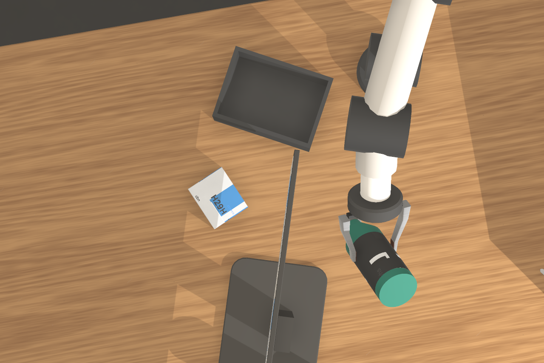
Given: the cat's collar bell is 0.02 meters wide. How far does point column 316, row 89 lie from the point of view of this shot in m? 2.59 meters
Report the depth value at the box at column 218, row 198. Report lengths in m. 2.56 meters
